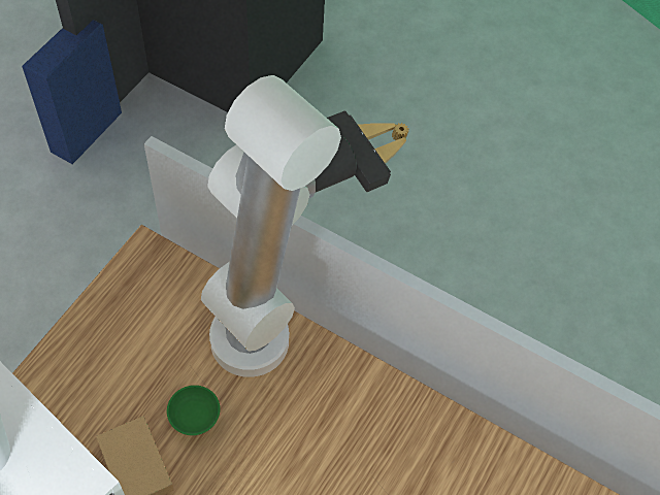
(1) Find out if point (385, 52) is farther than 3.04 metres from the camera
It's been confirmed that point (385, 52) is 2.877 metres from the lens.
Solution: No
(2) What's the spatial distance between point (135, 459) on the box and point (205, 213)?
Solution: About 0.402 metres
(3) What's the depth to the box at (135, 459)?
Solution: About 1.274 metres
